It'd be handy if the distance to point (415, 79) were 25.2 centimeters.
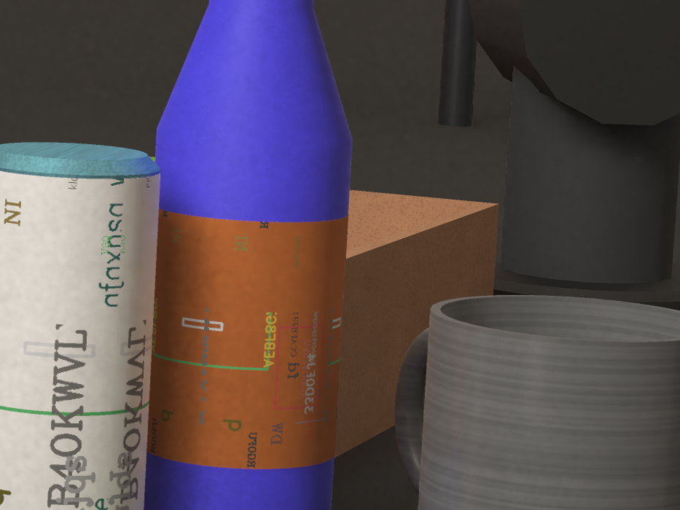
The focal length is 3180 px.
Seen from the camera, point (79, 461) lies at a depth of 91.8 centimeters.
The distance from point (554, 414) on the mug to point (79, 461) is 13.9 centimeters.
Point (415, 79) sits 301.7 centimeters from the camera.
